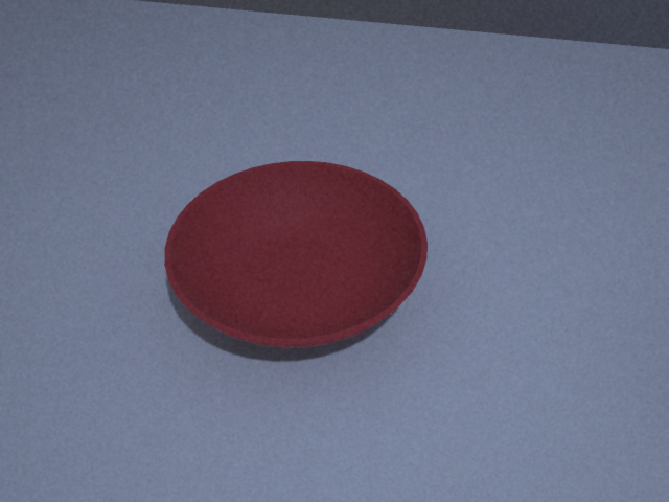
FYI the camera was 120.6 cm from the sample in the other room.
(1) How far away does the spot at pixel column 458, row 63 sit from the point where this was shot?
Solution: 47.4 cm
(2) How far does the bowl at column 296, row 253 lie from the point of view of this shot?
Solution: 30.7 cm
